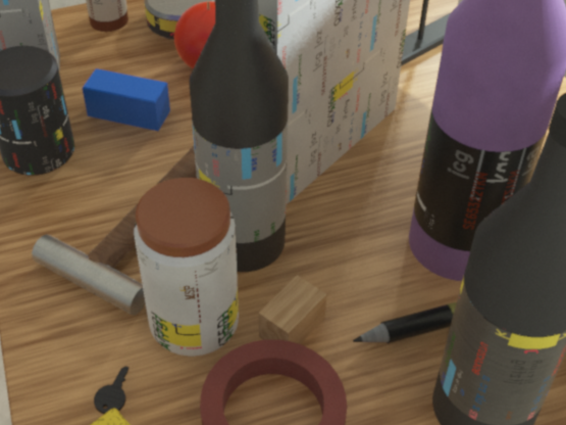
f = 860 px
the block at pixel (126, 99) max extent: 9 cm
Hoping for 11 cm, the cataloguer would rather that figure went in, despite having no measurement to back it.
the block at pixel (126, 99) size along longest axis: 9 cm
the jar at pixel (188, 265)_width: 7 cm
